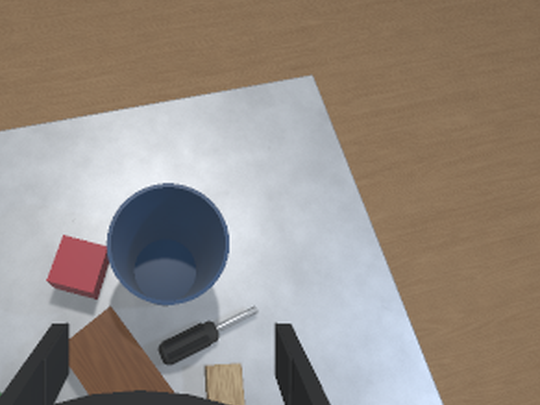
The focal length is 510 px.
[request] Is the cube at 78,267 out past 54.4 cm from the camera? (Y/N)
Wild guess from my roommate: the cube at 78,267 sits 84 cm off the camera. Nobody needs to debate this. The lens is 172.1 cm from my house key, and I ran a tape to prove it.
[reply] N
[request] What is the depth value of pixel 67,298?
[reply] 45.6 cm
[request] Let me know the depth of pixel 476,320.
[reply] 152.1 cm
